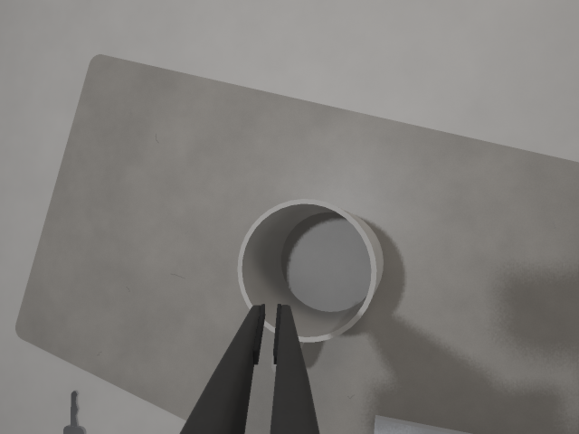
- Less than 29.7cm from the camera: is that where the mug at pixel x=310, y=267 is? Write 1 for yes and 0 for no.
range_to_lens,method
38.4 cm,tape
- 0
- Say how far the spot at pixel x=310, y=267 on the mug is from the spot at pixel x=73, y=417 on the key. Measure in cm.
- A straight line from the spot at pixel x=310, y=267 on the mug to the spot at pixel x=73, y=417 on the key would be 31.9cm long.
